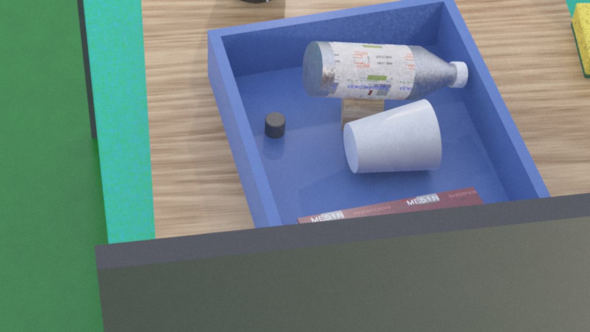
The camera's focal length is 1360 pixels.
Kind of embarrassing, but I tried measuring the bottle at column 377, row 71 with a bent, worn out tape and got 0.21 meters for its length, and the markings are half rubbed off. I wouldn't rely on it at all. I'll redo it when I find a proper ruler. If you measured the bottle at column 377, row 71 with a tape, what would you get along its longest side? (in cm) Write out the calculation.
Distance from the camera: about 155.5 cm
Edge pixels: (302, 68), (468, 75)
Apparent span = sqrt((468 - 302)^2 + (75 - 68)^2) = 166 px
True span = distance from the camera * apparent span / focal length = 155.5 * 166 / 1360 = 19.0 cm
